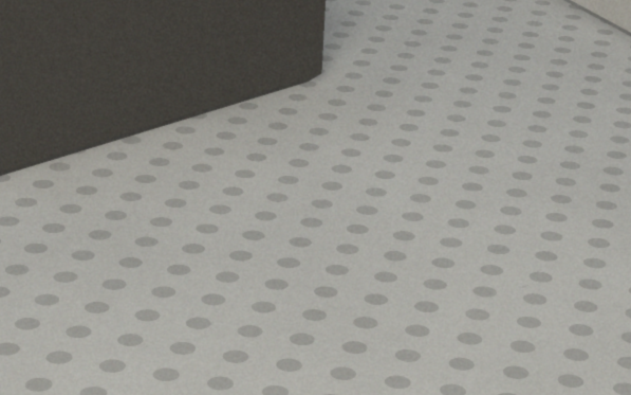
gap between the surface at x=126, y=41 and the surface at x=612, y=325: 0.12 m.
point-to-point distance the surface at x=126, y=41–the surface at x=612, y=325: 0.12 m.
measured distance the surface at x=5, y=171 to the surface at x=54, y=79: 0.02 m.
